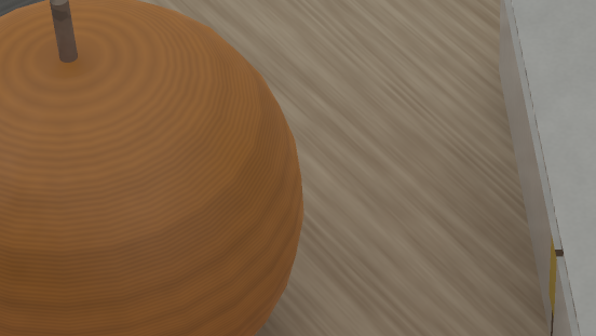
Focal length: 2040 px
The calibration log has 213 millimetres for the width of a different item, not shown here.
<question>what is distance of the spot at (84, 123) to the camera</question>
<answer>270 millimetres</answer>
